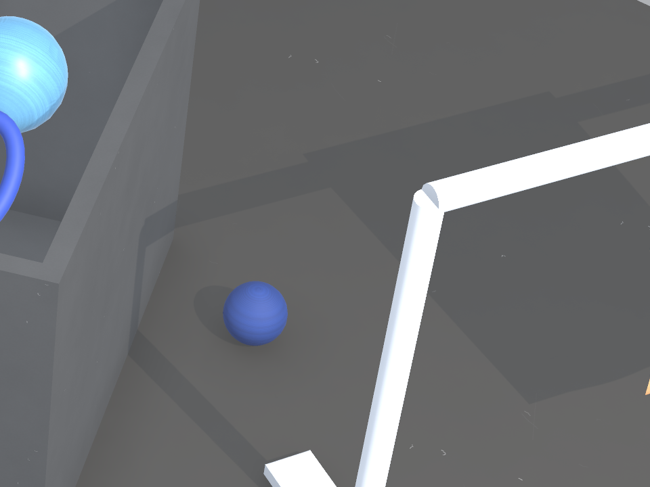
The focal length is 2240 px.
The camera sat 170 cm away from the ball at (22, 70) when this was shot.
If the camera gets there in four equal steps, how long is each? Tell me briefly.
Going by the figure you gave, it's 42.5 cm.
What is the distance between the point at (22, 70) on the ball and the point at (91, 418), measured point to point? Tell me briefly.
I get 27.9 cm.
